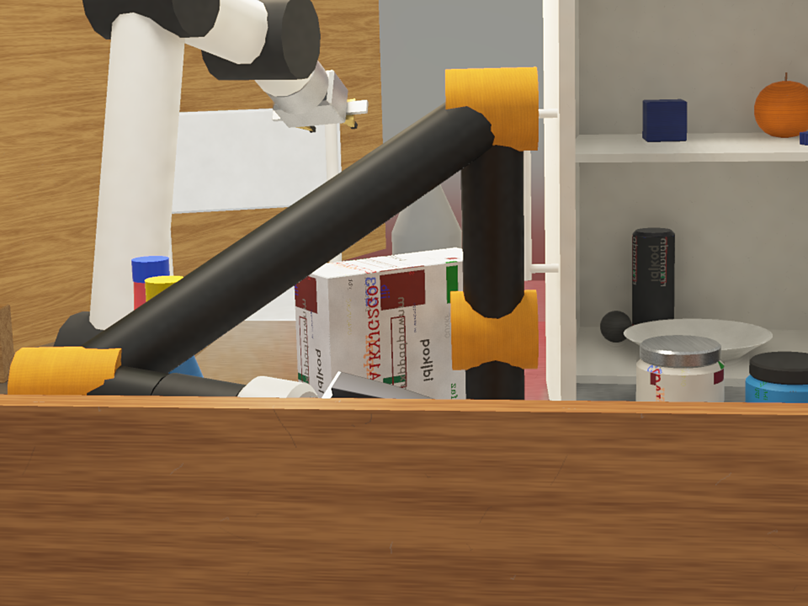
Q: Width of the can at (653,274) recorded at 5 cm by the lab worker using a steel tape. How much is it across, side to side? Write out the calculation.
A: Actual size ≈ 5.0 cm (as stated)
There's nothing to calculate: the width is 5.0 cm.
